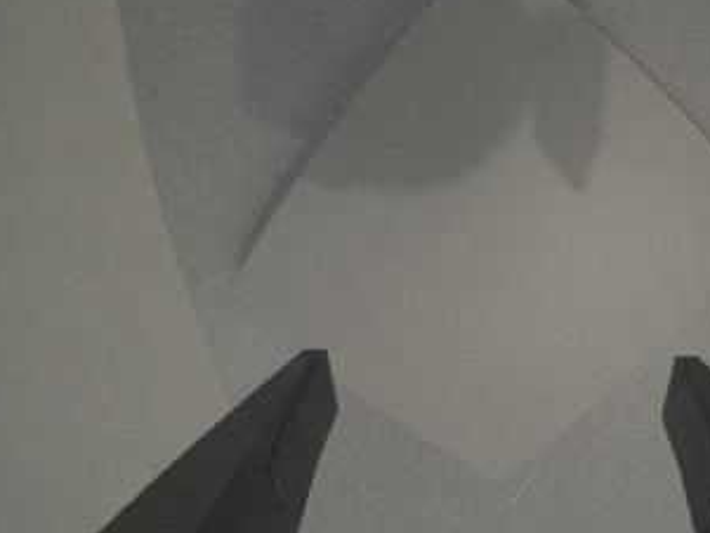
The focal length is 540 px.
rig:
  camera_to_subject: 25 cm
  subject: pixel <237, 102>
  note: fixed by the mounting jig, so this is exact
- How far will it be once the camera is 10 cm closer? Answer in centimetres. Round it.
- 15 cm
